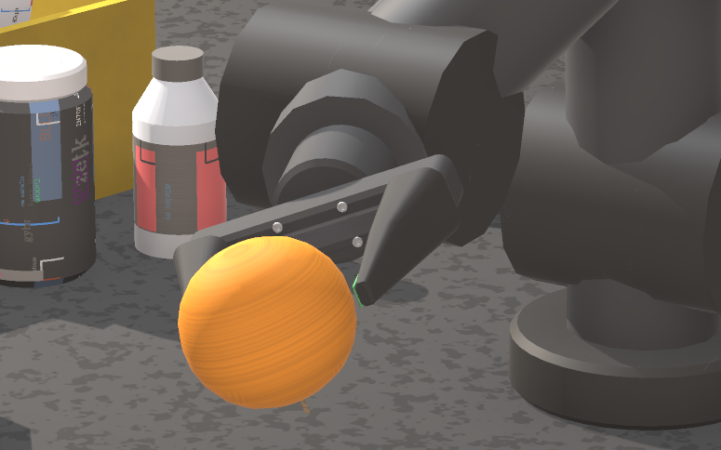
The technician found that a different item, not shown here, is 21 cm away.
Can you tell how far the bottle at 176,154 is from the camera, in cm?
257 cm
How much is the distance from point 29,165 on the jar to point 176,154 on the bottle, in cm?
10 cm
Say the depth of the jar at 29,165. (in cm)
252 cm
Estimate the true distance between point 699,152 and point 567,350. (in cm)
13 cm
